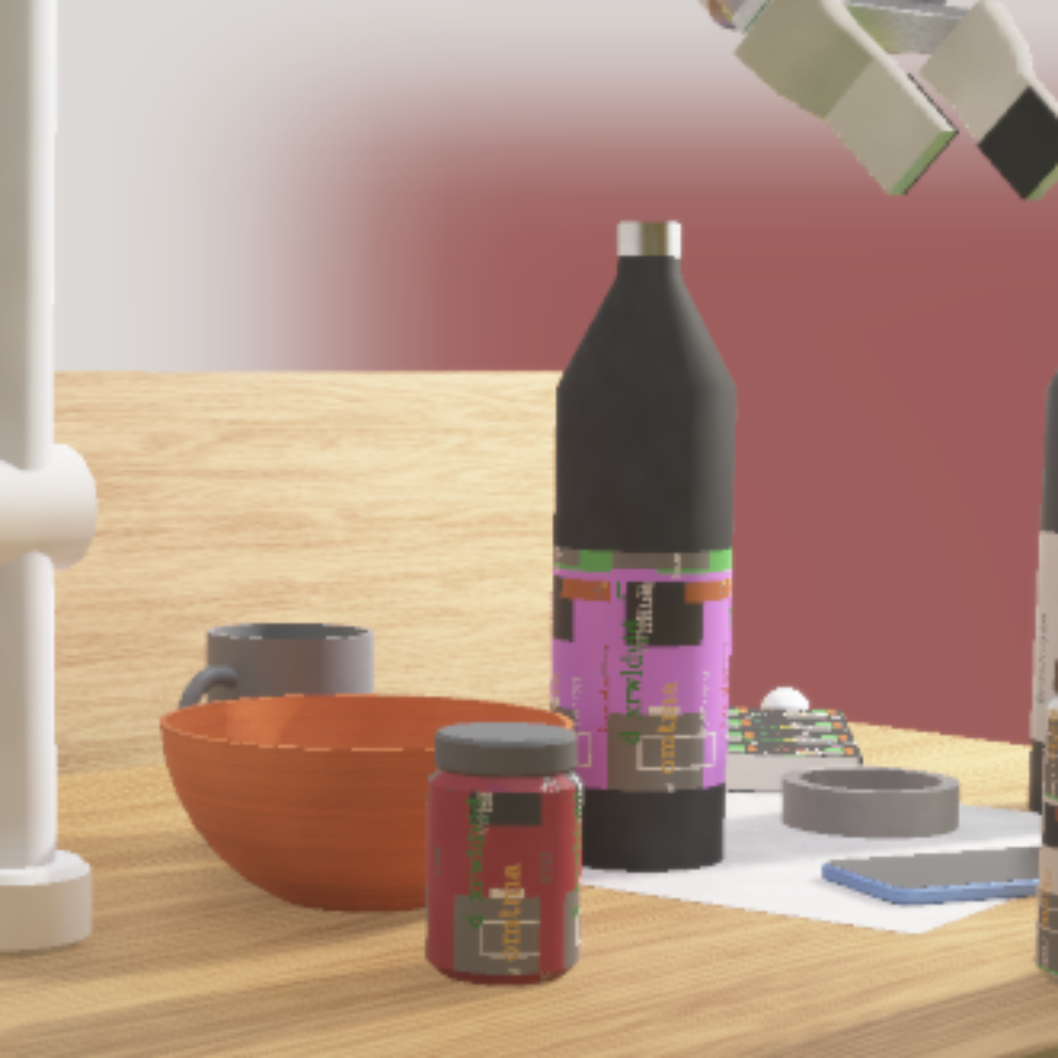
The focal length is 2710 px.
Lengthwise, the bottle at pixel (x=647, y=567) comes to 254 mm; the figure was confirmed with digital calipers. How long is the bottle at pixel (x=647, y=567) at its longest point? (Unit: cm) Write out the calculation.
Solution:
Physical size = 25.4 cm (from the question)
No estimate is needed, so the answer is 25.4 cm.
